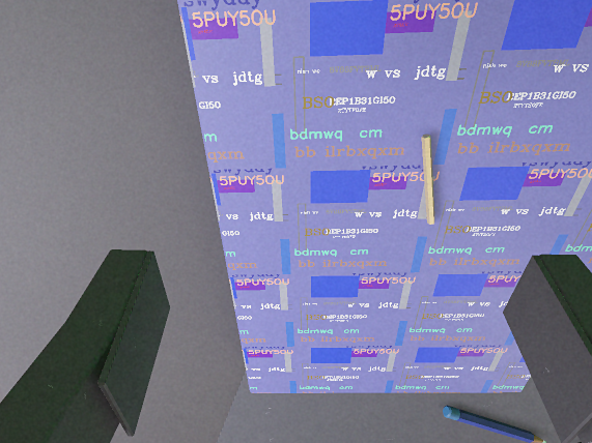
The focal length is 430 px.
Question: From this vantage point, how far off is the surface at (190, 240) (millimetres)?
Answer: 219 mm.

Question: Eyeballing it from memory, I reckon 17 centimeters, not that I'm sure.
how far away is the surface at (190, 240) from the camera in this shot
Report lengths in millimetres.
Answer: 219 mm.

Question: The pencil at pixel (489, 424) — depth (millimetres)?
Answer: 333 mm.

